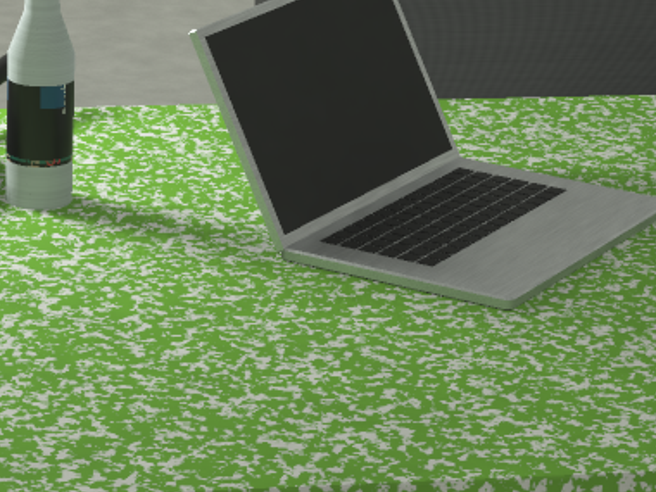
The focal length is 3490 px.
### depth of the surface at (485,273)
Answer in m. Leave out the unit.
2.98

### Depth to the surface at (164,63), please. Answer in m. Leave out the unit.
6.27

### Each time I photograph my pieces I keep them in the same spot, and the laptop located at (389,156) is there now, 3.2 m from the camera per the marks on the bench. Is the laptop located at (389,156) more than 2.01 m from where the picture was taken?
Yes.

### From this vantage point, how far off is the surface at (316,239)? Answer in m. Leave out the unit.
3.05

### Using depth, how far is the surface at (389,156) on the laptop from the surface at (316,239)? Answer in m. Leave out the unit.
0.18

